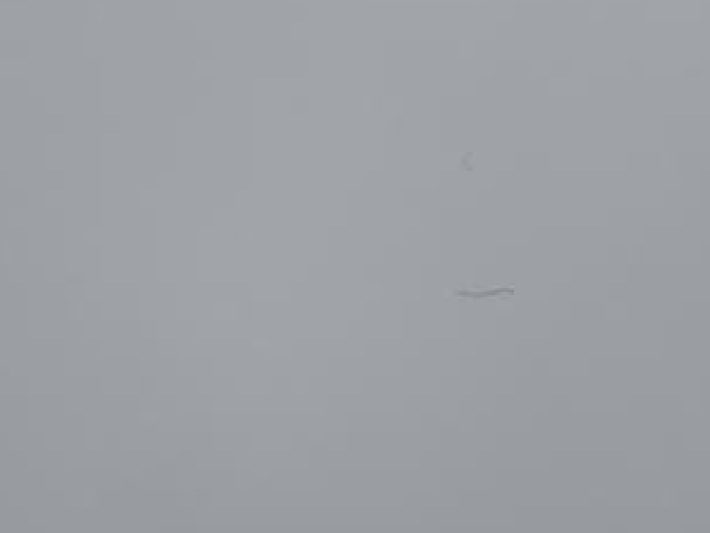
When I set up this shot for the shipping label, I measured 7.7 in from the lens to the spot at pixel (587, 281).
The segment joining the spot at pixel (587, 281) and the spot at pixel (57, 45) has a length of 2.4 in.
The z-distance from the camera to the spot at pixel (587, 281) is 7.7 in.
